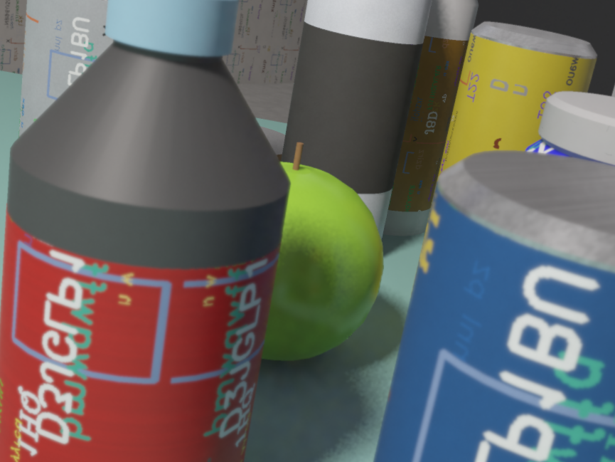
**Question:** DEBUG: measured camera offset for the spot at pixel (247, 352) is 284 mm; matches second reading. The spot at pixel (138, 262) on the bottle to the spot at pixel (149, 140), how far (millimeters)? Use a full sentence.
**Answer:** The 3D distance between the spot at pixel (138, 262) on the bottle and the spot at pixel (149, 140) comes to 34 mm.

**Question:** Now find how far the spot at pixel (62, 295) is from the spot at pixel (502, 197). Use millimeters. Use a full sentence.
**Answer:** Measured point to point, the spot at pixel (502, 197) and the spot at pixel (62, 295) are 130 mm apart.

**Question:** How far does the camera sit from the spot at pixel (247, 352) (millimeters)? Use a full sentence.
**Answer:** The z-distance from the camera to the spot at pixel (247, 352) is 284 mm.

